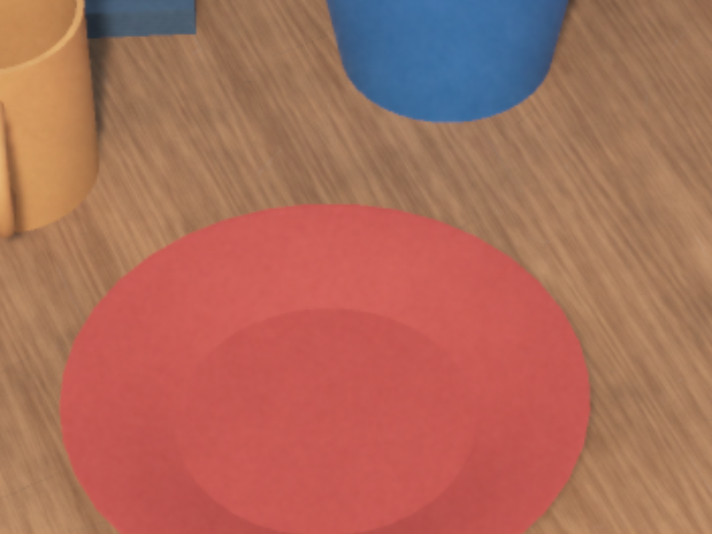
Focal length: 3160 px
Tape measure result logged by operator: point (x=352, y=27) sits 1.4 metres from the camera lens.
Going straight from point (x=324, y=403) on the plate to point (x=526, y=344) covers 0.1 metres.
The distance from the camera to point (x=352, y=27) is 1.4 metres.
